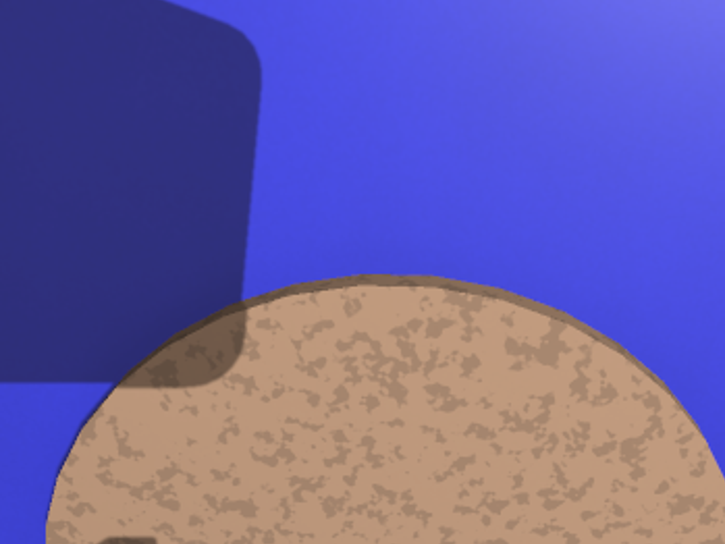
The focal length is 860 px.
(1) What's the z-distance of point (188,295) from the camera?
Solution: Somewhere near 11.6 centimeters.
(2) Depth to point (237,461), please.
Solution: I'd estimate 12.1 centimeters.
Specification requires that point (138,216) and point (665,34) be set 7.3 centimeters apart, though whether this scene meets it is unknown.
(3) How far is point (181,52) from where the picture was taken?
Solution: Estimated at 10.5 centimeters.
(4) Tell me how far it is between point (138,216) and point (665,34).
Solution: 6.8 centimeters
